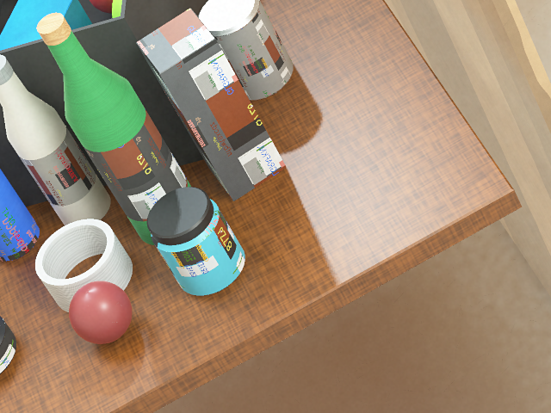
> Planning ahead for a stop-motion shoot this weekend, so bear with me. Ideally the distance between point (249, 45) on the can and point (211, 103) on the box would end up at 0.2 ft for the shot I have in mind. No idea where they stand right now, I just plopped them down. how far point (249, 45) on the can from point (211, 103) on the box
Approximately 0.5 ft.
